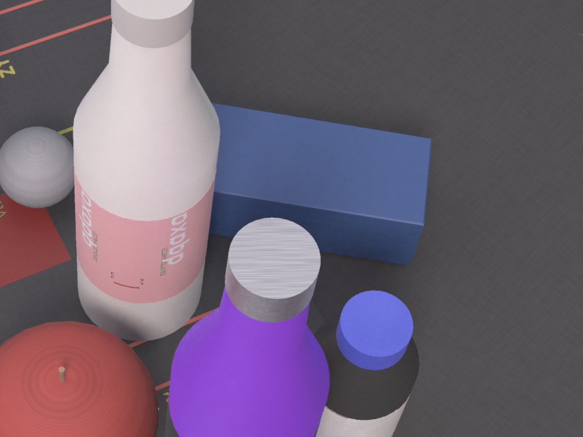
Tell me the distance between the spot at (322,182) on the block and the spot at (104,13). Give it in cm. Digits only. 17.3
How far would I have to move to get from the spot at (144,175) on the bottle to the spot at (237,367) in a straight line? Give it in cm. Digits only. 10.6
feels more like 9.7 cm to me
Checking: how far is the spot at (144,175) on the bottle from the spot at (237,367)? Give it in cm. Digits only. 10.6
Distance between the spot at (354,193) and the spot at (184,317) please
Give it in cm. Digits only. 10.1
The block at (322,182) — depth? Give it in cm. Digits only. 73.5
